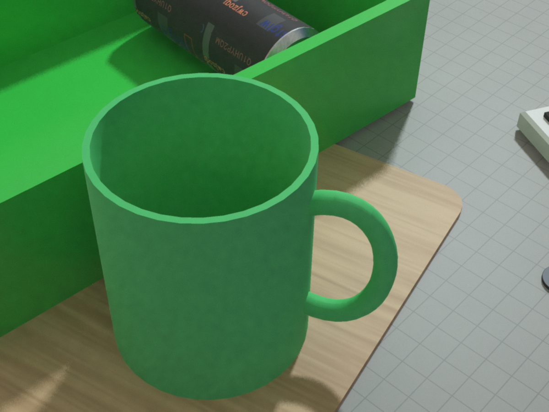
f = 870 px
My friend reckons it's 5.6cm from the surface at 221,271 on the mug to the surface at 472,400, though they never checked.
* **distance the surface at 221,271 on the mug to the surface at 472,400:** 13.8cm
